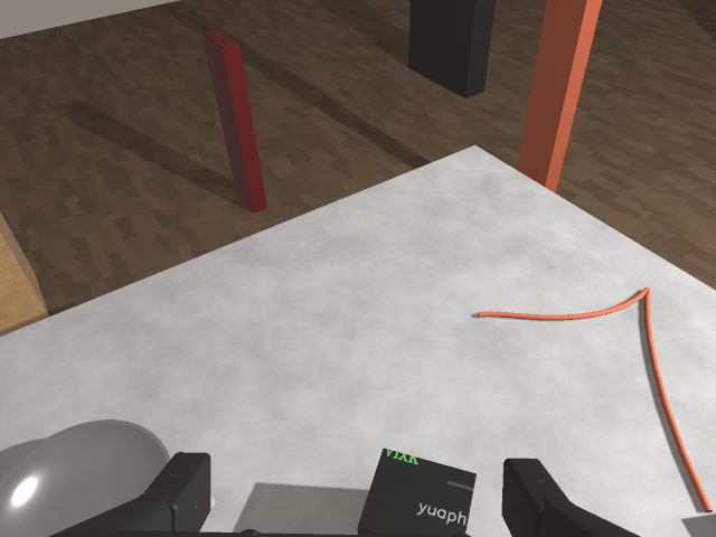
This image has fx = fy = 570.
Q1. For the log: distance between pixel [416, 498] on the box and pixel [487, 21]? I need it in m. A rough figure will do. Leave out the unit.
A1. 2.65

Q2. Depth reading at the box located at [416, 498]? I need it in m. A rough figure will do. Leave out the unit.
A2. 0.39

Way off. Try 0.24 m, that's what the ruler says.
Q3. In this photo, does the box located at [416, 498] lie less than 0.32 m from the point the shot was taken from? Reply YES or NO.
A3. YES

